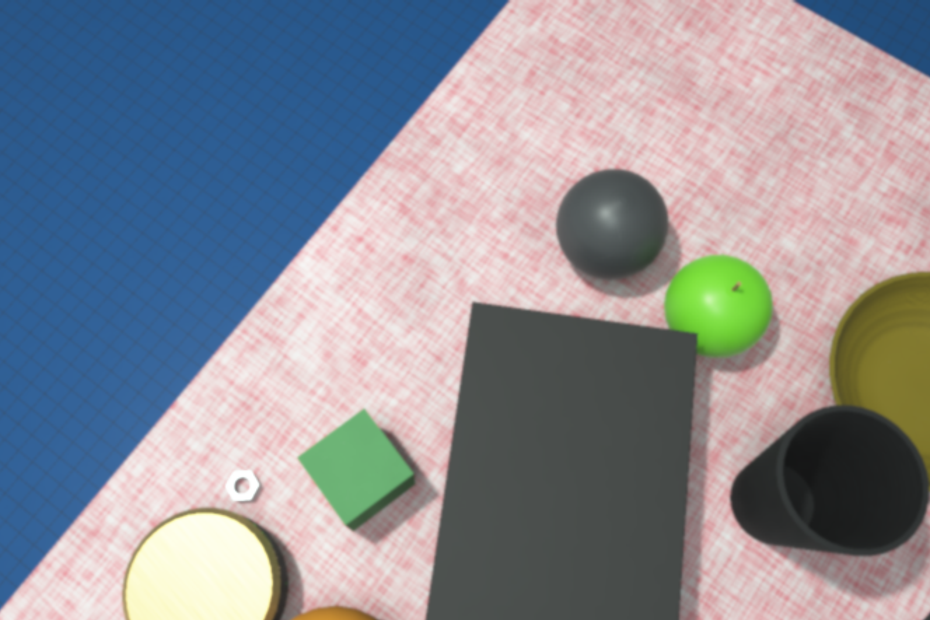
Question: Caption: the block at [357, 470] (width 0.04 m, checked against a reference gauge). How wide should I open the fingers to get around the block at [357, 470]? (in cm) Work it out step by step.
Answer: Real span ≈ 4.0 cm, as given
So the width is 4.0 cm.
